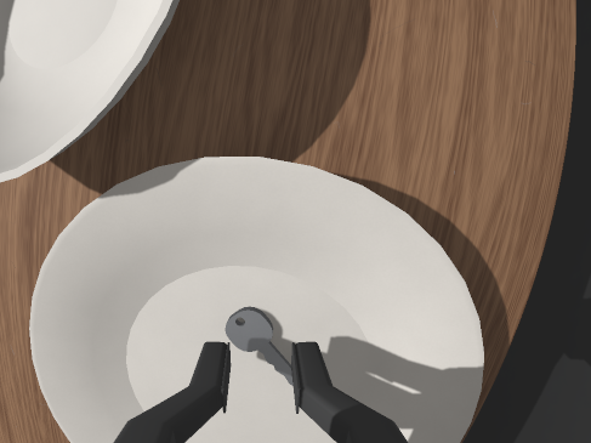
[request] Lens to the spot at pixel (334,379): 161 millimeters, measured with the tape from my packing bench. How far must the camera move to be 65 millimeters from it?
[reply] 96 millimeters
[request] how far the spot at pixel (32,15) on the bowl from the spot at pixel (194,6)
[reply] about 84 millimeters
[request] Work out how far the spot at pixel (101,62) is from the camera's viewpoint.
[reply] about 135 millimeters
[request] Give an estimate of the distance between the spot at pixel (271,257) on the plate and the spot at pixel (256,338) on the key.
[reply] about 35 millimeters
